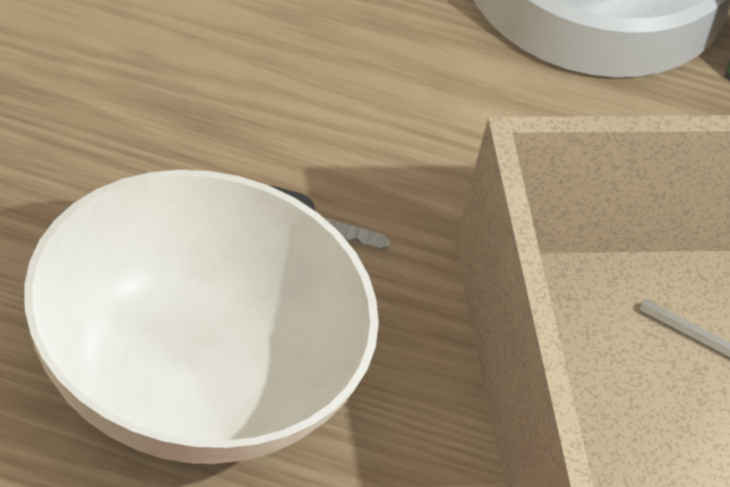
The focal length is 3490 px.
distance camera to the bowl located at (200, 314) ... 4 feet
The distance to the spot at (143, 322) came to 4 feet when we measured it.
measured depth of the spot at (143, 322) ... 4 feet
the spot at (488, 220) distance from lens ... 4 feet
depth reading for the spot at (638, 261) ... 4 feet
